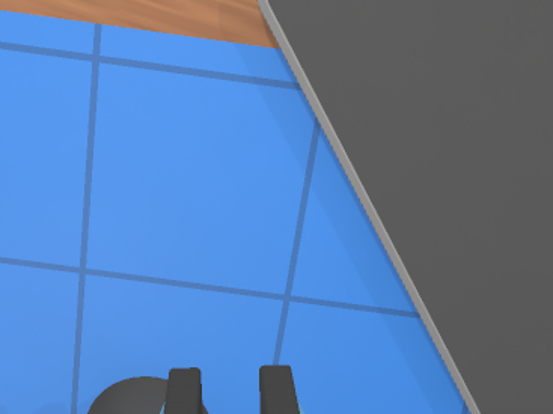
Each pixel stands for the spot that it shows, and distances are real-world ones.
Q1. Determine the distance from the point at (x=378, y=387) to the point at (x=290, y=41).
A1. ~96 millimeters

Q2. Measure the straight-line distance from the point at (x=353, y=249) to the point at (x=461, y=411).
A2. Straight line: 58 millimeters.

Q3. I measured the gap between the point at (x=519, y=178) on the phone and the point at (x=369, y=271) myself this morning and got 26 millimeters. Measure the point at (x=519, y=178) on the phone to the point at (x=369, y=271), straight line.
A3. I get 26 millimeters.

